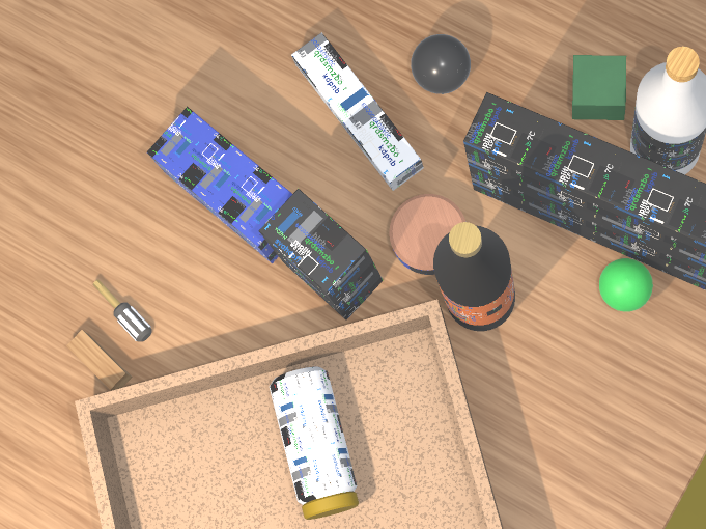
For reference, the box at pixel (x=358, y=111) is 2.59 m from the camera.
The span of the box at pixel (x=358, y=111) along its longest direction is 0.26 m.
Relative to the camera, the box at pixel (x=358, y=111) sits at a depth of 2.59 m.
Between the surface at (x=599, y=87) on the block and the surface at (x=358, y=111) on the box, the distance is 0.36 m.
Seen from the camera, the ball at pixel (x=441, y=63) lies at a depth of 2.56 m.
